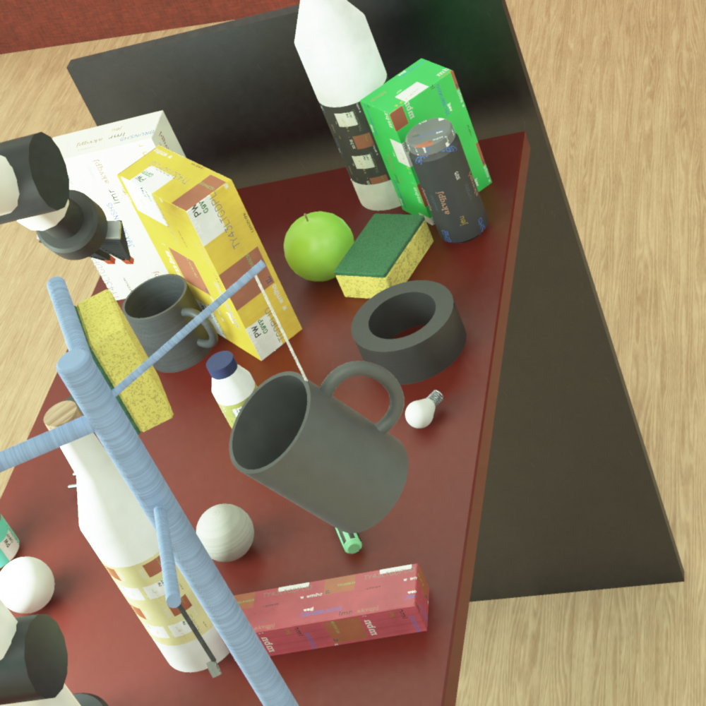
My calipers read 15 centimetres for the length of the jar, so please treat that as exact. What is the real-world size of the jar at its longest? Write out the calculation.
Physical size = 15.0 cm, as given
There's nothing to calculate: the length is 15.0 cm.
